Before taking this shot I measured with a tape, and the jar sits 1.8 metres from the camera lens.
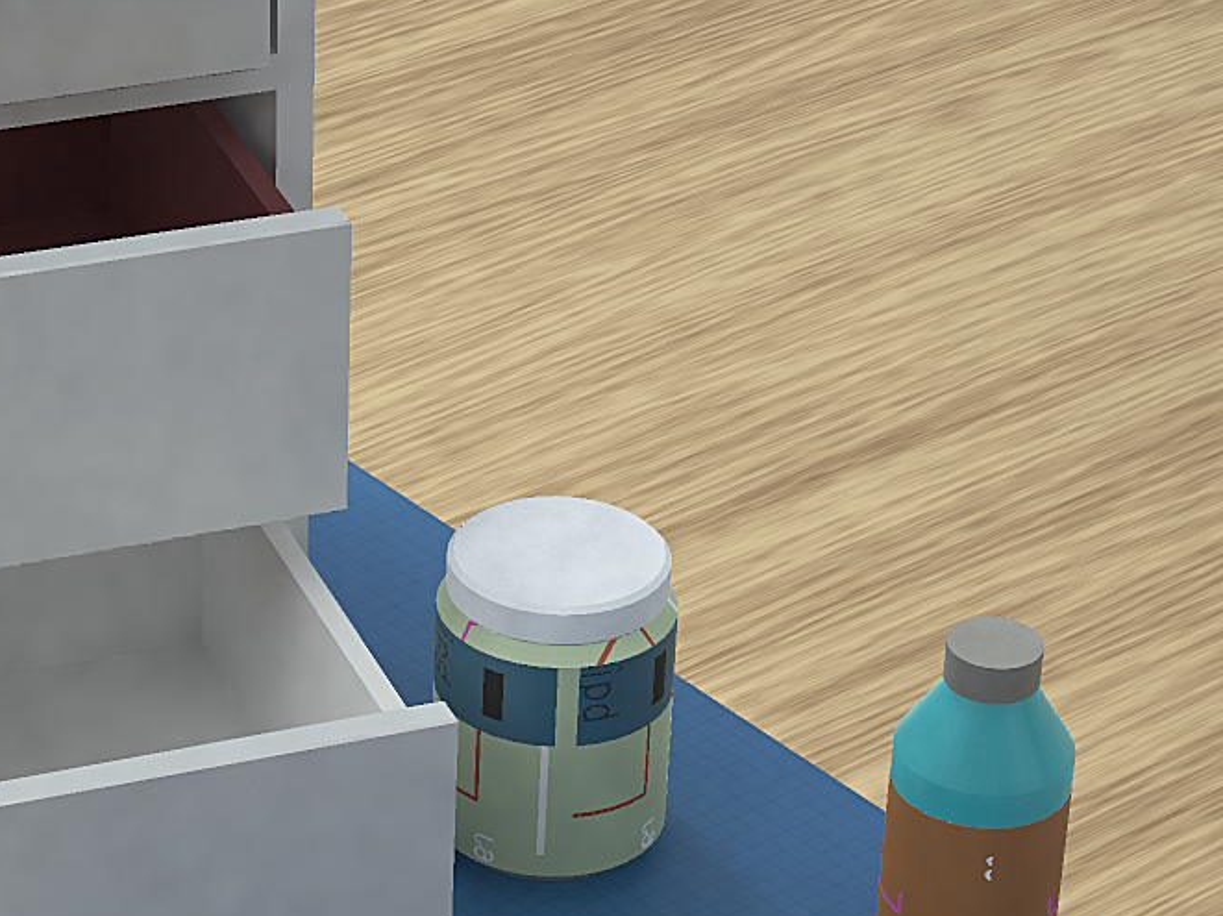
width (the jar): 0.1 metres
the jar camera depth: 1.8 metres
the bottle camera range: 1.7 metres
